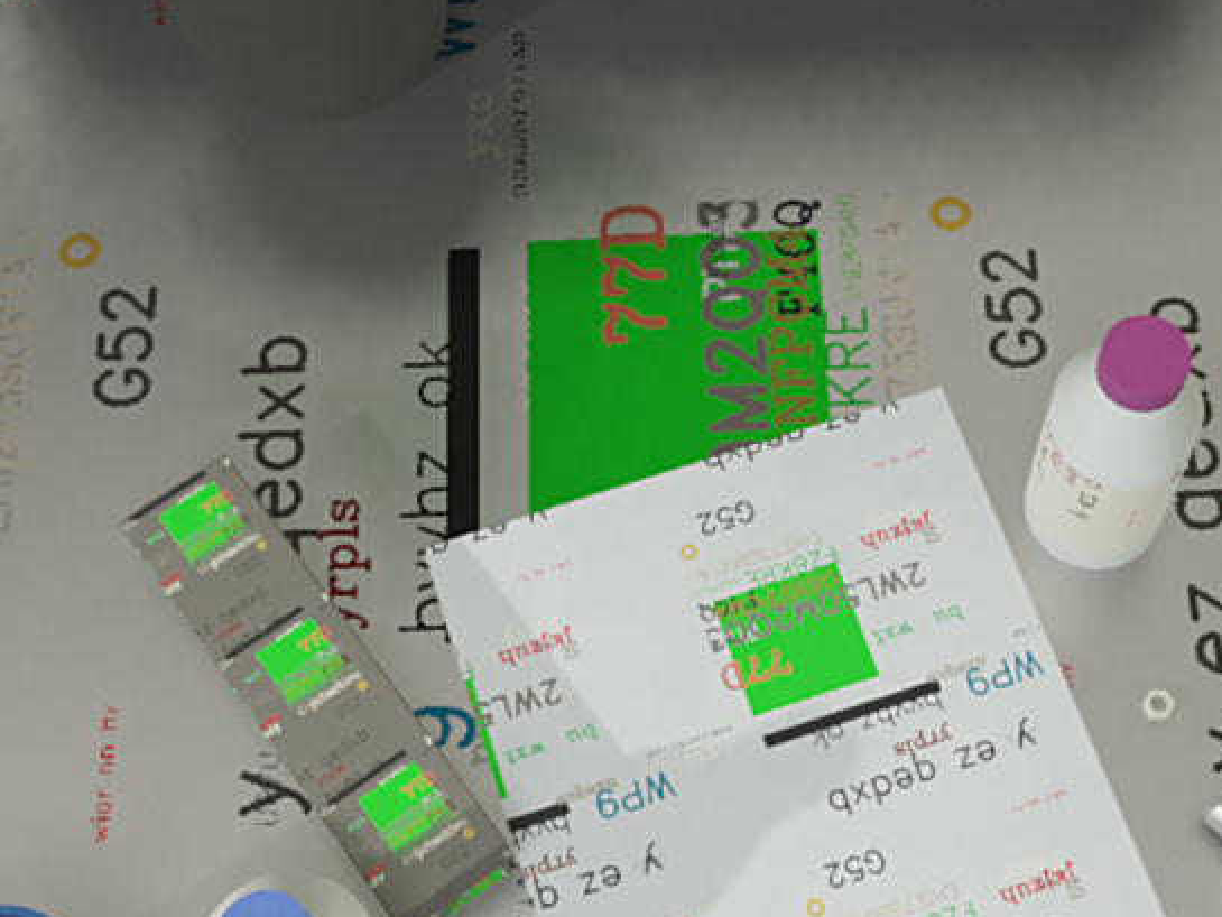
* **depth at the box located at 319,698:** 79.1cm
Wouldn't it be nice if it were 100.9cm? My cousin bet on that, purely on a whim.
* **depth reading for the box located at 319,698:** 79.1cm
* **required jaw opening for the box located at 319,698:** 4.6cm
